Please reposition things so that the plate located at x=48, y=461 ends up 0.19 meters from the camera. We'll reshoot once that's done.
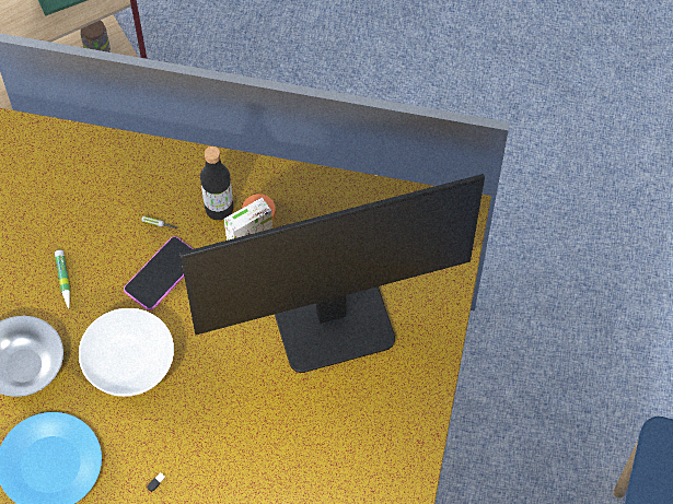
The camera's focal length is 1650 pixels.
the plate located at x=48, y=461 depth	3.21 meters
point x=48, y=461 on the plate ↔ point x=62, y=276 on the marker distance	0.39 meters
